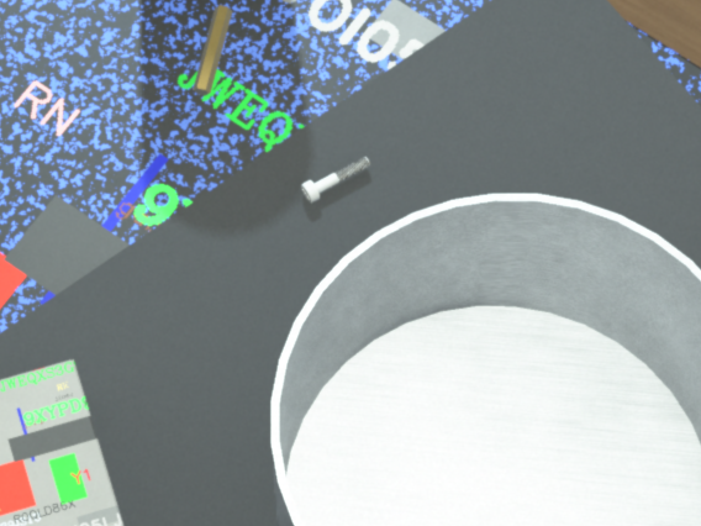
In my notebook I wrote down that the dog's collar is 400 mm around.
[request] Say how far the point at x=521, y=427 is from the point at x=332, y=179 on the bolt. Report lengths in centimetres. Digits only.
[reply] 14.4
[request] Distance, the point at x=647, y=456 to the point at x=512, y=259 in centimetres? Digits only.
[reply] 10.7
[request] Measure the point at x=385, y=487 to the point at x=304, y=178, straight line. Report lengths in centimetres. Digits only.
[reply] 15.3
